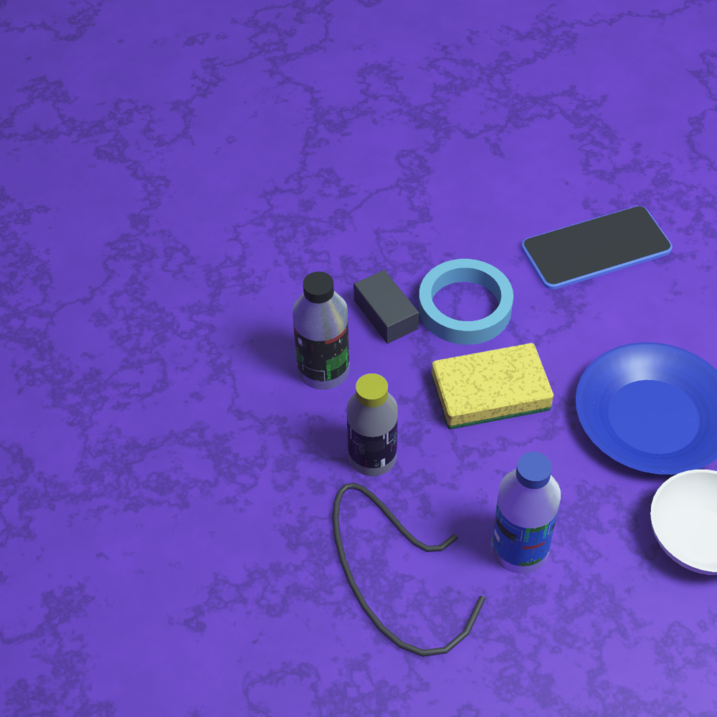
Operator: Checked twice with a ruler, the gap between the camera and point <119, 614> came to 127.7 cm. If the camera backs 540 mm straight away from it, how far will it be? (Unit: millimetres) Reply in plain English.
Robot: Going by the figure you gave, it's 1817 mm.
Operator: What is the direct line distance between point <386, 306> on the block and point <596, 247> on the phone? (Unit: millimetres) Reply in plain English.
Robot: Point <386, 306> on the block and point <596, 247> on the phone are 282 mm apart.
